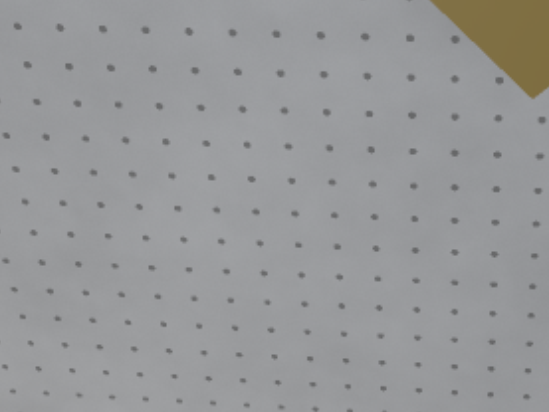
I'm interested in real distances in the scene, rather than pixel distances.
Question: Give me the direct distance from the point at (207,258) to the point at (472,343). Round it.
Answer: 11 centimetres

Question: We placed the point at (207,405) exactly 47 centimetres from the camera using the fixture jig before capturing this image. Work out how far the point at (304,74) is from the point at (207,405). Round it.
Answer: 18 centimetres

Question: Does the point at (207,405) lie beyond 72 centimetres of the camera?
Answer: No

